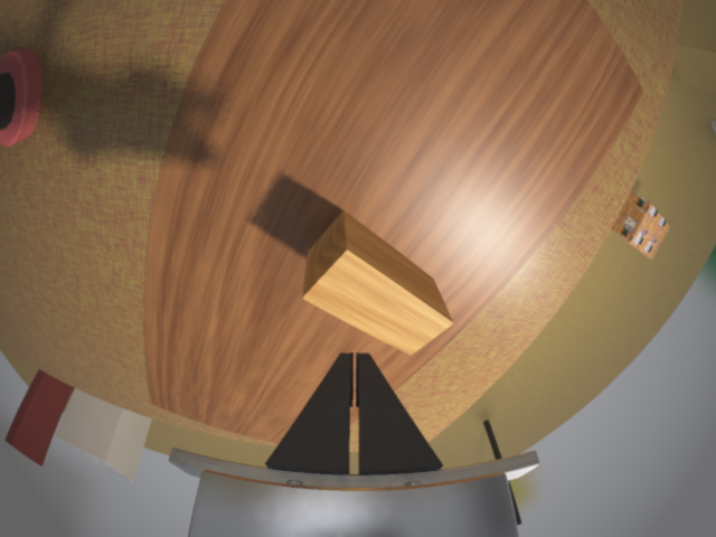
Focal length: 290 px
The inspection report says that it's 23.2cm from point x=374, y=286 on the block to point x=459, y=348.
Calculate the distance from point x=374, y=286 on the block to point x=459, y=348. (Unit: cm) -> I get 23.2 cm.
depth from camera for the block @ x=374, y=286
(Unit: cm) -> 21.1 cm.
